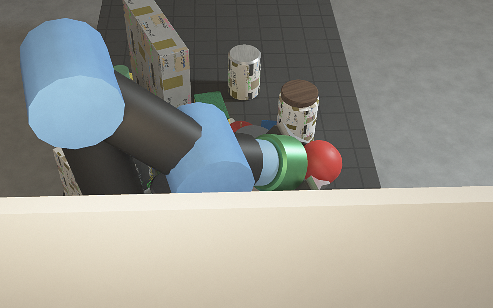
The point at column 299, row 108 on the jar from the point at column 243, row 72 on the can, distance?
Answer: 20cm
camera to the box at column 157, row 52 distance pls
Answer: 113cm
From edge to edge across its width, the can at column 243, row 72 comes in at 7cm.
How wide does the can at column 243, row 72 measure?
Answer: 7cm
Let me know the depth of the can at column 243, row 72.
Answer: 135cm
